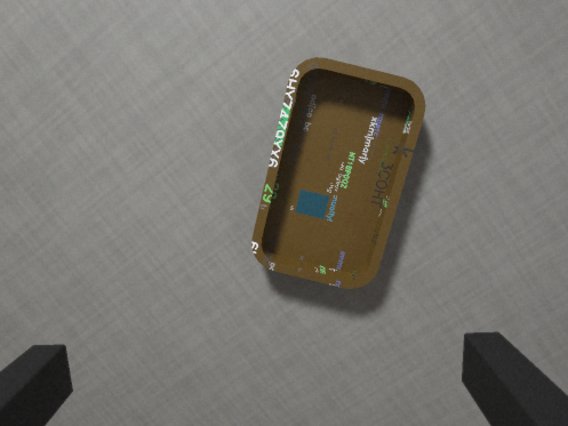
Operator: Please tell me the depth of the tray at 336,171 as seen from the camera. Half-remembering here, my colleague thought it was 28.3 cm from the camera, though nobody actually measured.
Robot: approx. 23.8 cm
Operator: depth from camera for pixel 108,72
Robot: approx. 23.9 cm
